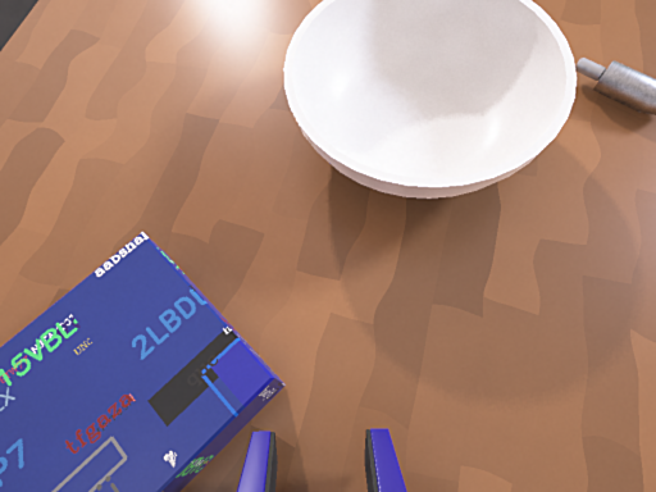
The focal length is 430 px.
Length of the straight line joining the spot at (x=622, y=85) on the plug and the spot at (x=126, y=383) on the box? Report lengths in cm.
The distance is about 20.4 centimetres.
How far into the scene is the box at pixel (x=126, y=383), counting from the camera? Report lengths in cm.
Approximately 12.4 centimetres.
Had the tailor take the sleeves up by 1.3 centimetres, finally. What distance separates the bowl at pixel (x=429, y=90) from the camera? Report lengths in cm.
Roughly 18.1 centimetres.
